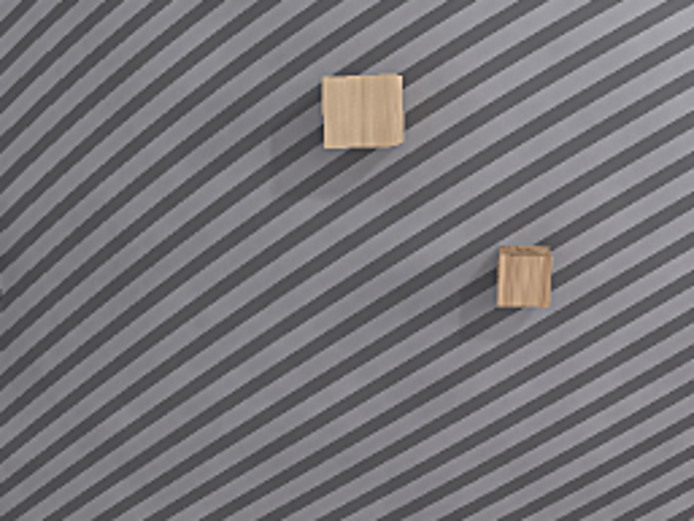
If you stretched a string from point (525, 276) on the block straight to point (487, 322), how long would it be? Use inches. 2 in
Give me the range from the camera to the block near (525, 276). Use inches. 17 in
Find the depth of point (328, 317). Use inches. 19.3 in
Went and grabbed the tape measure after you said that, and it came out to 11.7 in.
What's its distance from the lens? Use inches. 11.7 in
